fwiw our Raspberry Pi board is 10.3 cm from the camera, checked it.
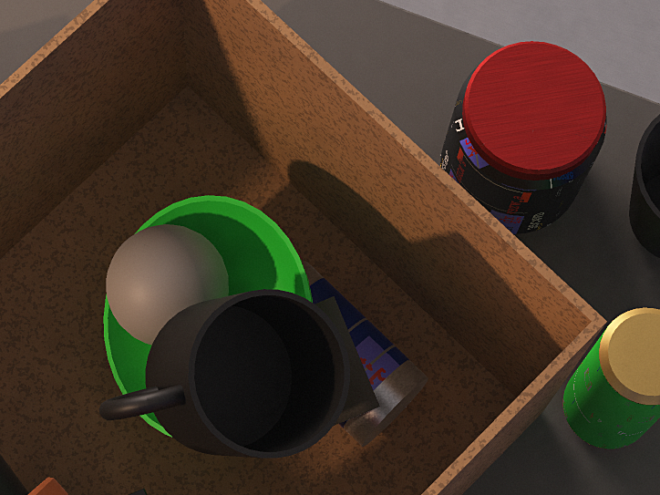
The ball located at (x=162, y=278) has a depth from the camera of 111.3 cm.
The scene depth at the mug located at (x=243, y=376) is 109.5 cm.
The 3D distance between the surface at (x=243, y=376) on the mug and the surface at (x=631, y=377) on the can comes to 20.5 cm.
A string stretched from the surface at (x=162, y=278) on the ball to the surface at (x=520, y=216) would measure 22.9 cm.
